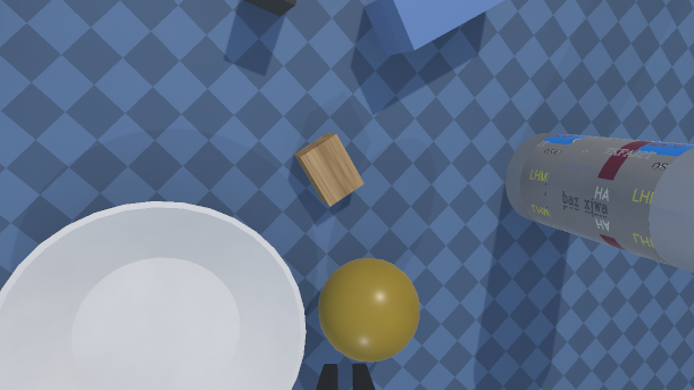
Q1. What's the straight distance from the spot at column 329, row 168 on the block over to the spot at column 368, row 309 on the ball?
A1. It comes to 3.1 in.

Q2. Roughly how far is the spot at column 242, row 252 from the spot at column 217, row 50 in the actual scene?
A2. 4.2 in or so.

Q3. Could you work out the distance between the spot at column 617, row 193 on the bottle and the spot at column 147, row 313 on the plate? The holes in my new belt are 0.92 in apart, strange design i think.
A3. My estimate is 9.8 in.

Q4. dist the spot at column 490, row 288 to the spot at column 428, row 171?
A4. Just about 3.8 in.

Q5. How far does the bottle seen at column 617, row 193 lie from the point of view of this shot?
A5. Close to 10 in.

